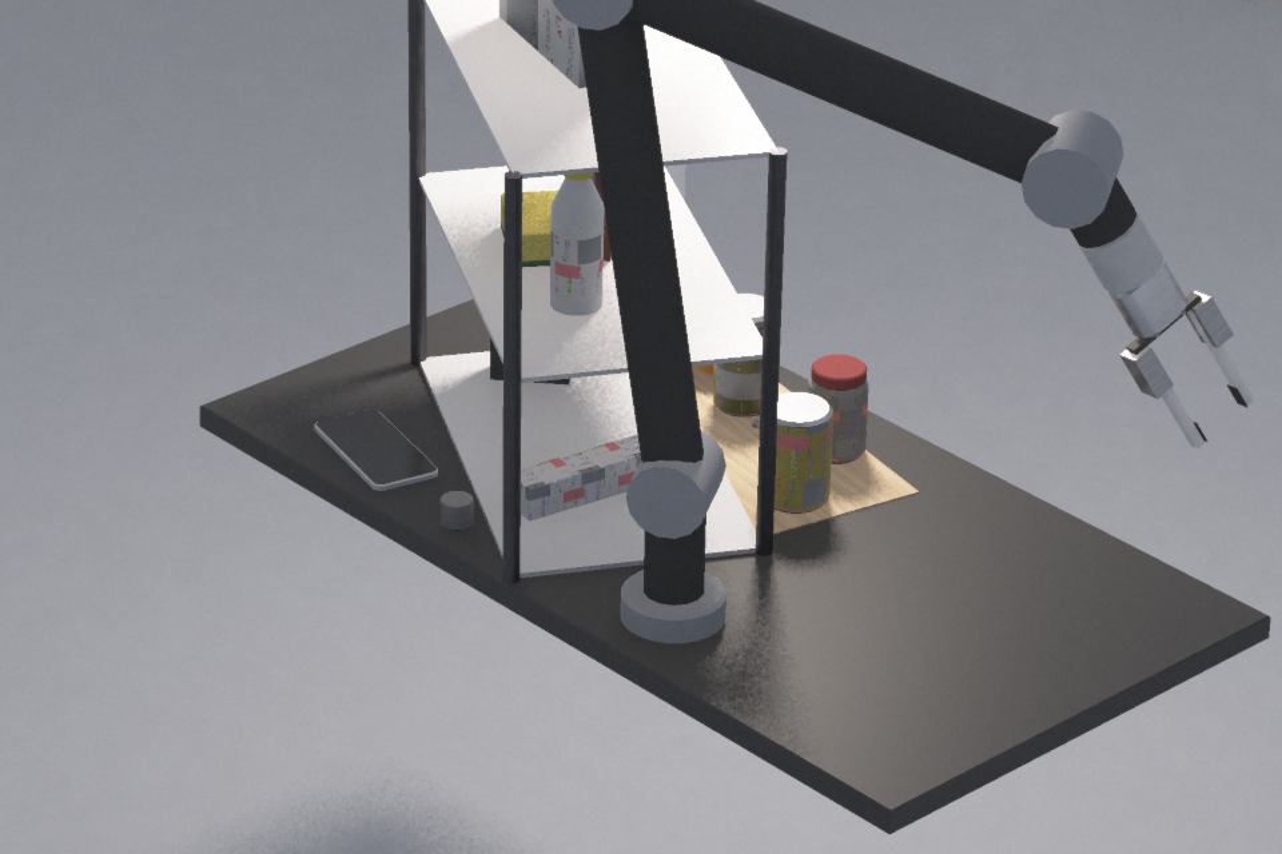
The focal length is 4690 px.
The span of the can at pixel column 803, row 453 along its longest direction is 0.13m.
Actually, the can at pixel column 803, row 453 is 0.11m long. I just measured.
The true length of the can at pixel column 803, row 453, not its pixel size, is 0.11m.
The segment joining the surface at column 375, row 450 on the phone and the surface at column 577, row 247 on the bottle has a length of 0.34m.
